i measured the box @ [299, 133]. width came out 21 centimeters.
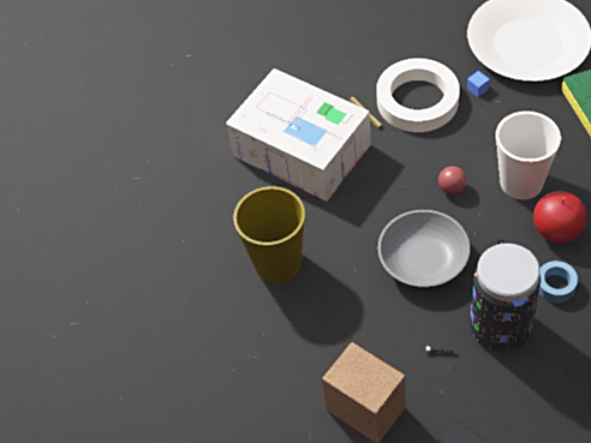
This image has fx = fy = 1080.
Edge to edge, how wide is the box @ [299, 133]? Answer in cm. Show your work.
Real size: about 21.0 cm (given)
There's nothing to calculate: the width is 21.0 cm.
